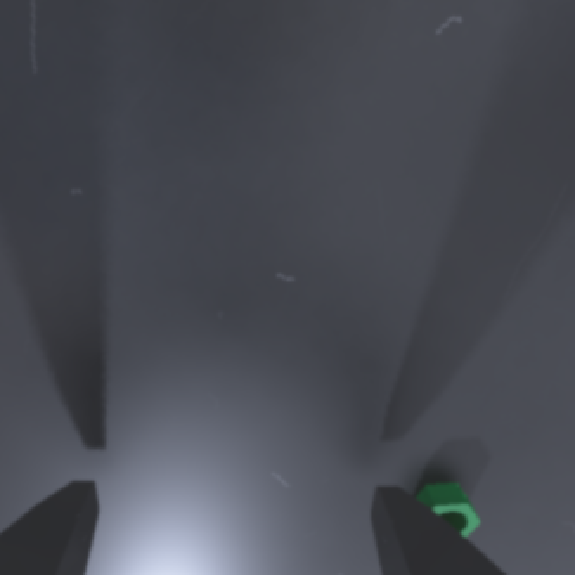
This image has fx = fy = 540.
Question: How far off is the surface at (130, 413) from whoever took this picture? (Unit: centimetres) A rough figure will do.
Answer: 11 centimetres

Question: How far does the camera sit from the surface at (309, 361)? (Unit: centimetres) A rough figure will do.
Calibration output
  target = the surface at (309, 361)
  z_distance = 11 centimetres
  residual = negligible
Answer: 11 centimetres

